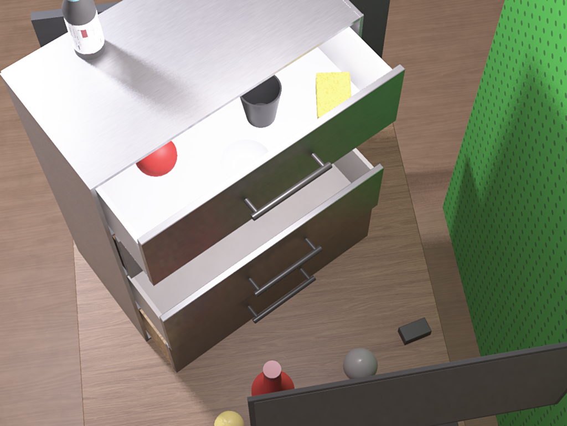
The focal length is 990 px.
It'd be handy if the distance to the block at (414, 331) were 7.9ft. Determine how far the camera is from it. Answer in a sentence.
Relative to the camera, the block at (414, 331) sits at a depth of 6.4ft.
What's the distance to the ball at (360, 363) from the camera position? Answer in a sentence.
The distance between the lens and the ball at (360, 363) is 6.1ft.
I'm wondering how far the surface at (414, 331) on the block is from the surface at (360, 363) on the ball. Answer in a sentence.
The direct distance between the surface at (360, 363) on the ball and the surface at (414, 331) on the block works out to 0.5ft.
